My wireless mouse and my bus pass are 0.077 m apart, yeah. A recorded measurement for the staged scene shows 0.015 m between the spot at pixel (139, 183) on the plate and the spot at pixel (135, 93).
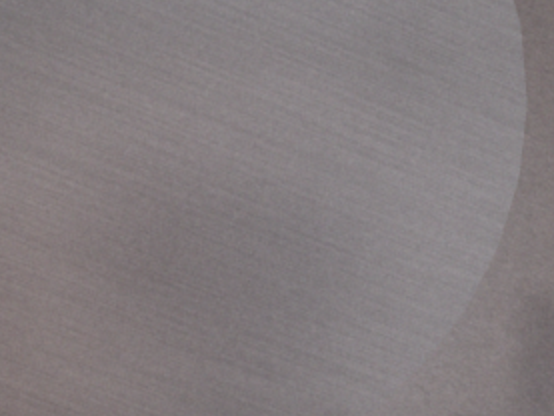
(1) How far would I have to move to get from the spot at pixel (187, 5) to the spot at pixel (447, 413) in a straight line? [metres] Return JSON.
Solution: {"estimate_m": 0.082}
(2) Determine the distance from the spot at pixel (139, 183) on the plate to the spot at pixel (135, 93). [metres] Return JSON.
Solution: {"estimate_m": 0.015}
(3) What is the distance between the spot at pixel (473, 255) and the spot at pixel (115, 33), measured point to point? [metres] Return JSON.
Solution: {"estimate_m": 0.067}
